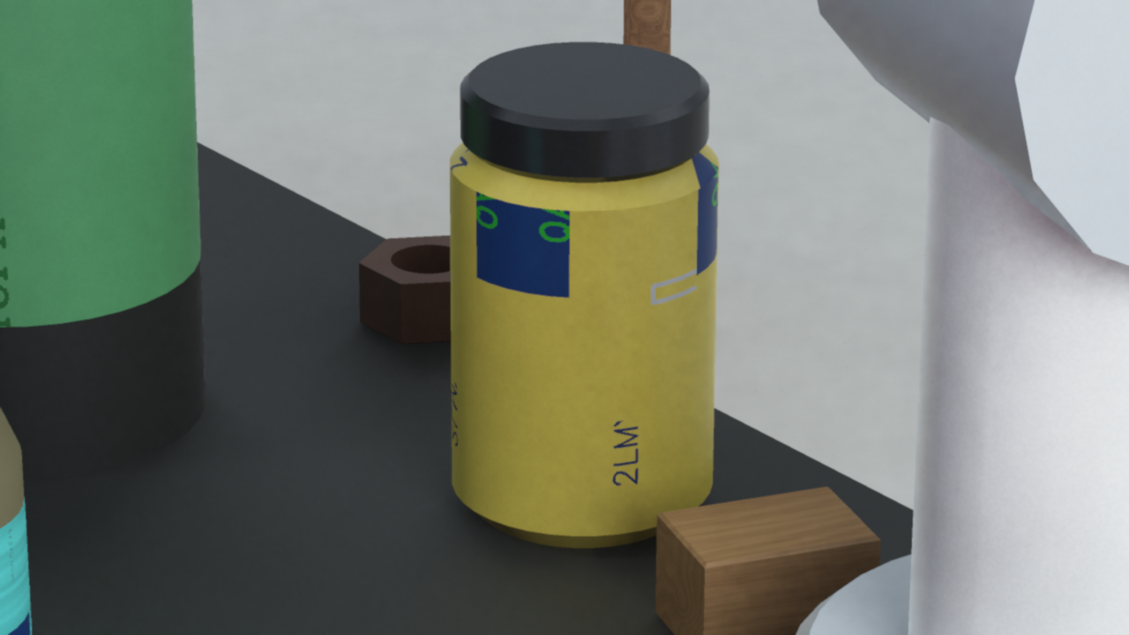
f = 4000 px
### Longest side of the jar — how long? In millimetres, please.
117 millimeters

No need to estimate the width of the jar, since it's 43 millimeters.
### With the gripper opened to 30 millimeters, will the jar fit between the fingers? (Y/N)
N

